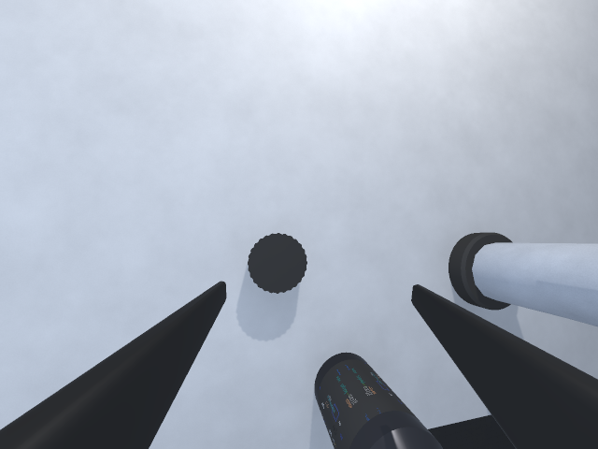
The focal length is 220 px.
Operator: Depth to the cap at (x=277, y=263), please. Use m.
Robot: 0.21 metres
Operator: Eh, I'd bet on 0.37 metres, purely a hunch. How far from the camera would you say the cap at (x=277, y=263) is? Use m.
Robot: 0.21 metres
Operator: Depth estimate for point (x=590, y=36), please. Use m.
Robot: 0.35 metres
